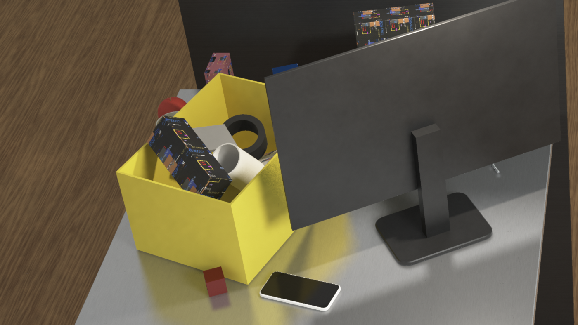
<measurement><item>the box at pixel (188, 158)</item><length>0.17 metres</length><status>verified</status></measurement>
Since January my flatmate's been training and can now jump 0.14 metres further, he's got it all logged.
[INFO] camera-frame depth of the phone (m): 2.36
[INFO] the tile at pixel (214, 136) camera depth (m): 2.51
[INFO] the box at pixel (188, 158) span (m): 0.17
